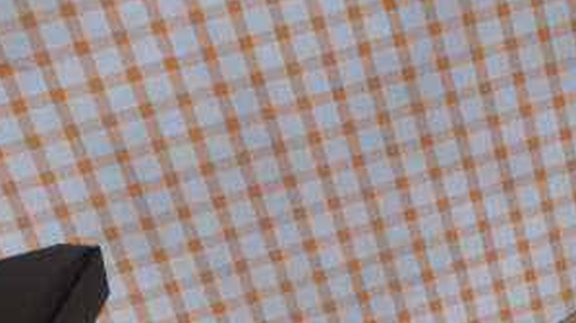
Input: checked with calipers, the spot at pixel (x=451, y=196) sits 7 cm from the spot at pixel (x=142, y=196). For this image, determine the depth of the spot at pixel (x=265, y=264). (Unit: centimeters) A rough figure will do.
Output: 17 cm.
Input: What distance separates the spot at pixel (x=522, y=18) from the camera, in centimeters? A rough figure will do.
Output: 16 cm.
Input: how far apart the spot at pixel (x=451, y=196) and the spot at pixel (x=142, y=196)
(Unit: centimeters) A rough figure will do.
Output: 7 cm.
